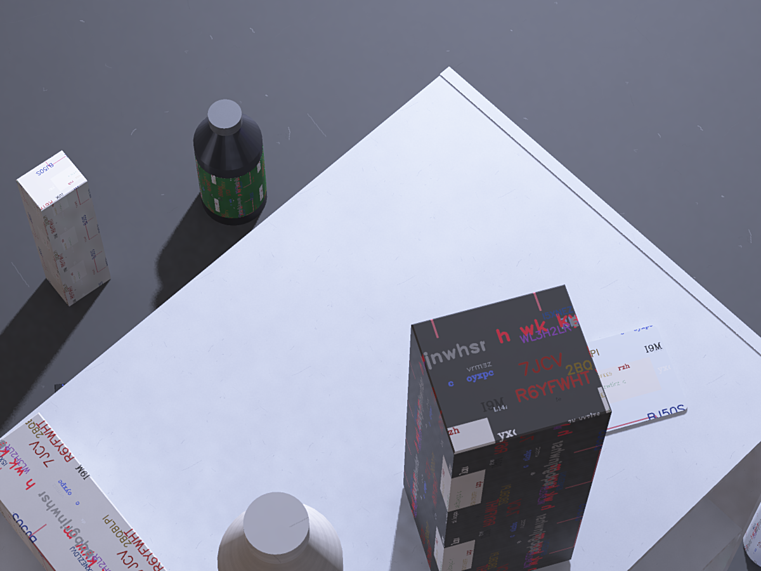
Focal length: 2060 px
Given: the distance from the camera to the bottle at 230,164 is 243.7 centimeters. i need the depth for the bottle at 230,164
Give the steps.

Depth ≈ 243.7 cm (given)
No estimate is needed, so the answer is 243.7 cm.
